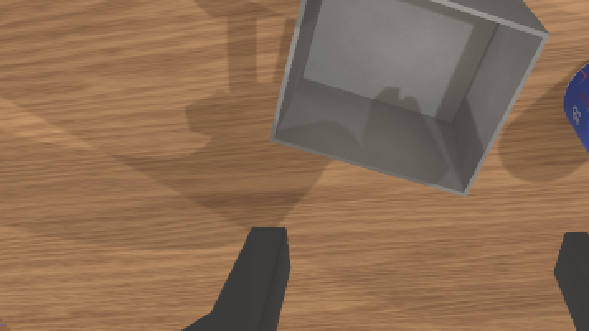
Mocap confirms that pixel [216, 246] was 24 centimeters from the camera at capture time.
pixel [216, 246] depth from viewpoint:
24 centimeters.
